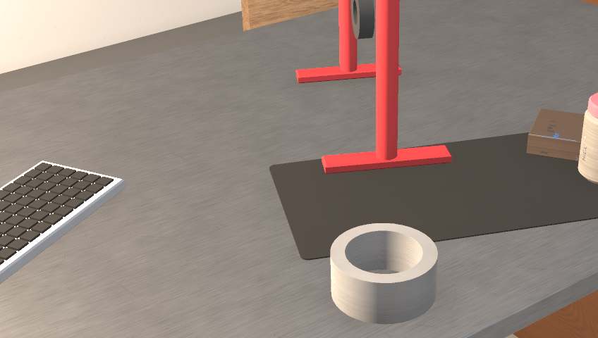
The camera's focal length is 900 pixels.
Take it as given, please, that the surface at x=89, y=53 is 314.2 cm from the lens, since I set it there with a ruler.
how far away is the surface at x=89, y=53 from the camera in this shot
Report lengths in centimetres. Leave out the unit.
314.2
